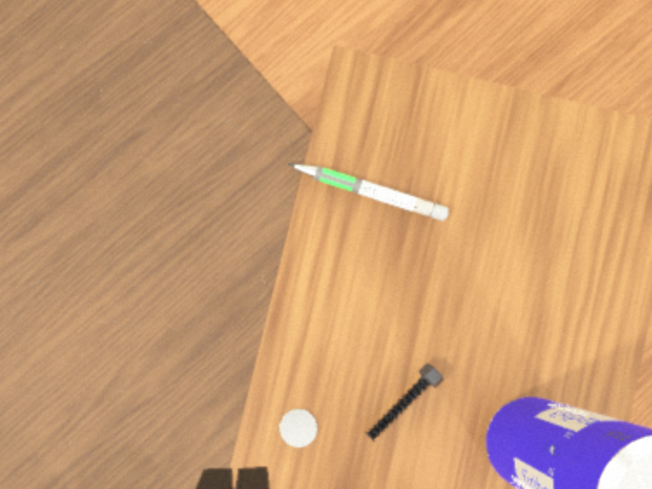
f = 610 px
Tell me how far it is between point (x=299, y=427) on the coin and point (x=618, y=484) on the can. Approx. 17 centimeters.
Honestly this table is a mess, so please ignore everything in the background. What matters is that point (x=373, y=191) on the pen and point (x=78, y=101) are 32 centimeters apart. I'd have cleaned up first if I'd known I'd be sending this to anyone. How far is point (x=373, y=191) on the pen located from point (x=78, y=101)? 32 centimeters.
